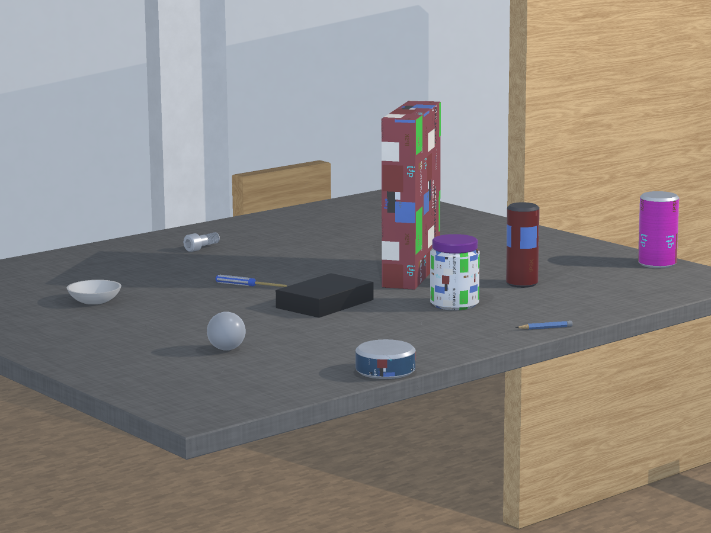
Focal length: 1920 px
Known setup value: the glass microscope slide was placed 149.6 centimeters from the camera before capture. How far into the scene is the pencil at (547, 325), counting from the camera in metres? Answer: Approximately 2.93 m
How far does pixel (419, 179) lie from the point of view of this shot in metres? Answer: Approximately 3.14 m
